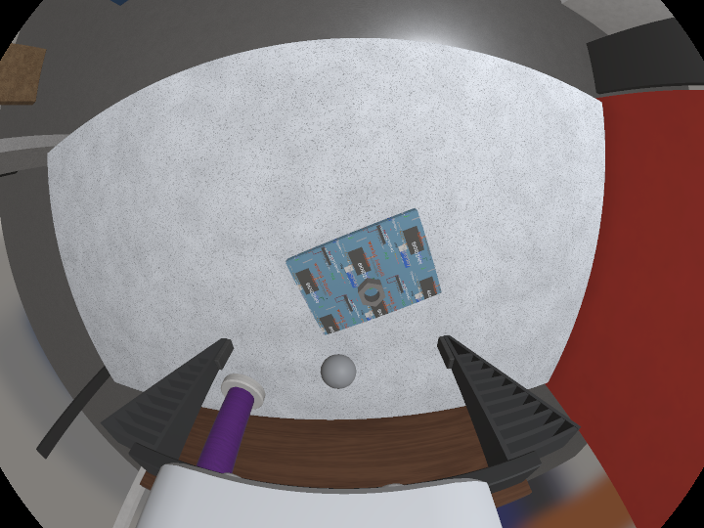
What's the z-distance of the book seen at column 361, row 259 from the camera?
12.9 in.
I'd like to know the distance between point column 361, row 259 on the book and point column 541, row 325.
15.5 in.
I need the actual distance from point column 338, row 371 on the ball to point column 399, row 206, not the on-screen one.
9.8 in.
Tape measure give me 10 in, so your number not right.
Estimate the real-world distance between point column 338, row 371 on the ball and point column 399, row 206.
10 in.
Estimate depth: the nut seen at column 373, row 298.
13.6 in.
